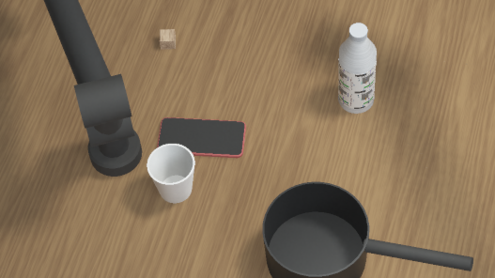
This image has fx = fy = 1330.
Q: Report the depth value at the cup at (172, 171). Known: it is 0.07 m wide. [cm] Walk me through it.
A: Actual span = 7.0 cm (given)
Edges: (149, 173), (193, 173)
Apparent span = 193 - 149 = 44 px
Distance = focal length * actual span / apparent span = 1330 * 7.0 / 44 = 211.6 cm
